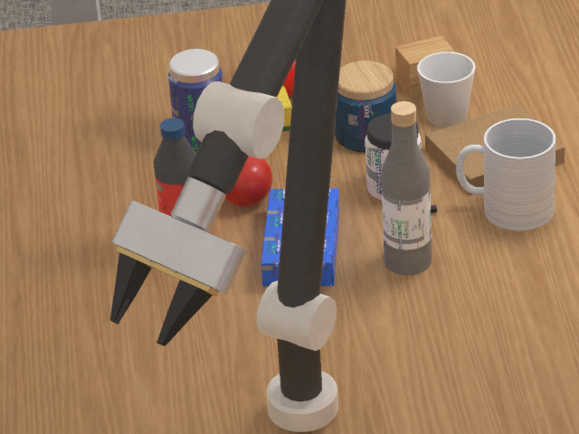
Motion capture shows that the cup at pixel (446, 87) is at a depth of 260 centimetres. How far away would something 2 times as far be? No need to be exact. 520 centimetres
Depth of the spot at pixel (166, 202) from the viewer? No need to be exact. around 244 centimetres
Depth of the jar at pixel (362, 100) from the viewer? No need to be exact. around 257 centimetres
